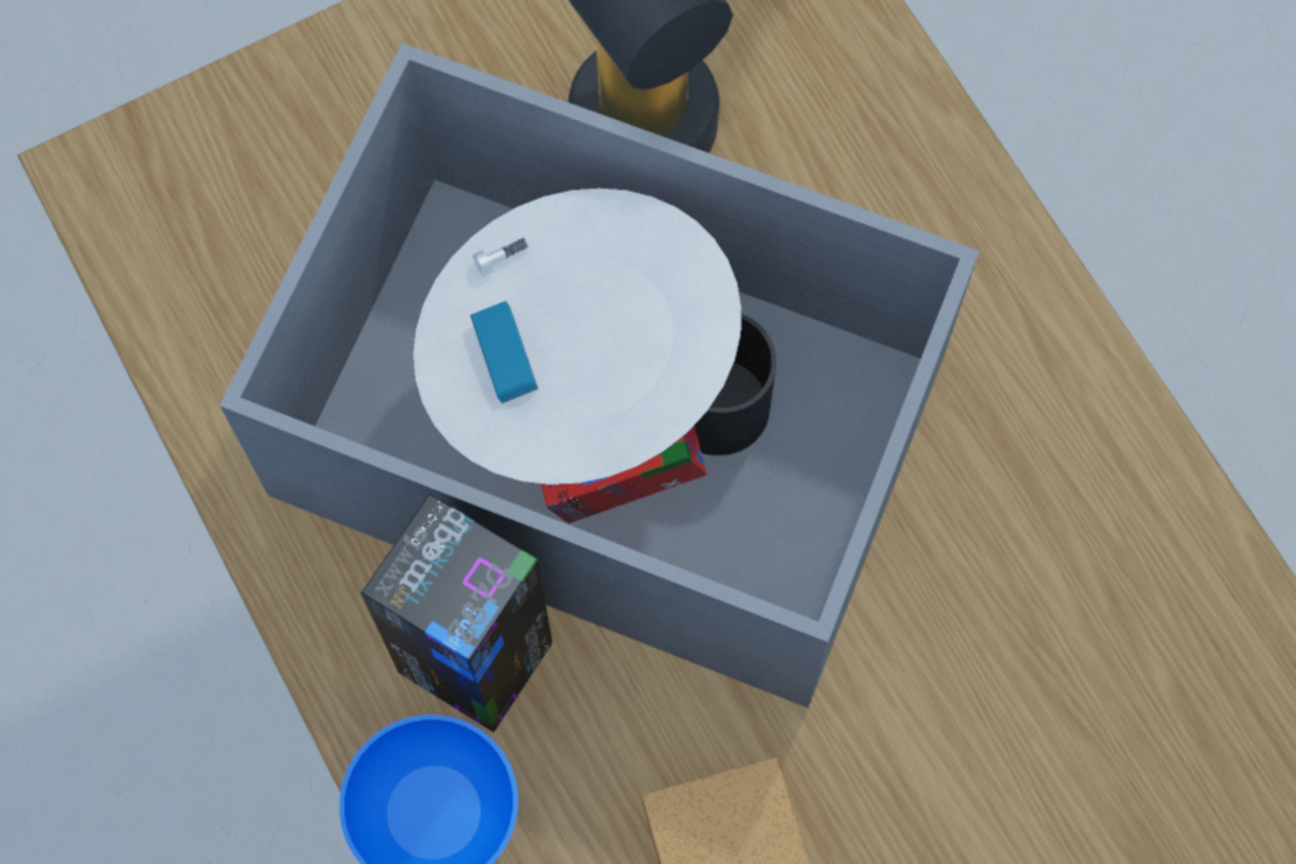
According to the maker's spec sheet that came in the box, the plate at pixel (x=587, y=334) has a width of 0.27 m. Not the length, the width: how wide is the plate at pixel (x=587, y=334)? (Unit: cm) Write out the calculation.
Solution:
Real size ≈ 27.0 cm (as stated)
Answer: 27.0 cm
